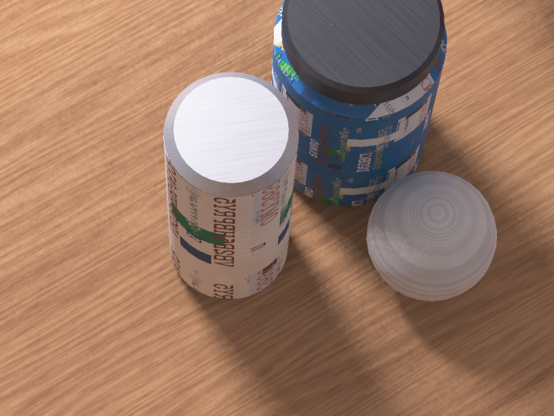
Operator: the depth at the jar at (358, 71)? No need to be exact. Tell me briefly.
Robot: Roughly 0.85 metres.
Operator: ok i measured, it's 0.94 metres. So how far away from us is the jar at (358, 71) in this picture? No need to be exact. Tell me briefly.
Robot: According to the information above, 0.94 metres.
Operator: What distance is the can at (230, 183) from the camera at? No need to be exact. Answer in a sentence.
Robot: It's 0.91 metres away.
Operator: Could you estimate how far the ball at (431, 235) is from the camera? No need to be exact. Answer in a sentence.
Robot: The depth is 1 metre.
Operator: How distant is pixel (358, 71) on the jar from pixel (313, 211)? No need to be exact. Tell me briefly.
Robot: Straight line: 0.14 metres.
